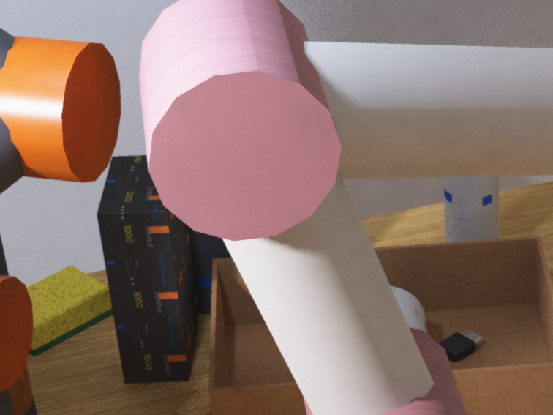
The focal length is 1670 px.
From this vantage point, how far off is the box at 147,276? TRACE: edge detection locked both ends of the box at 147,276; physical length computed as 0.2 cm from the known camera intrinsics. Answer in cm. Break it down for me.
0.2 cm can't be right, so I'll go by the picture.
Real size ≈ 20.2 cm
Endpoints: (131, 156), (168, 381)
Size in the image = sqrt((168 - 131)^2 + (381 - 156)^2) = 228 px
Depth = focal length * real size / size in the image = 1670 * 20.2 / 228 = 148.0 cm
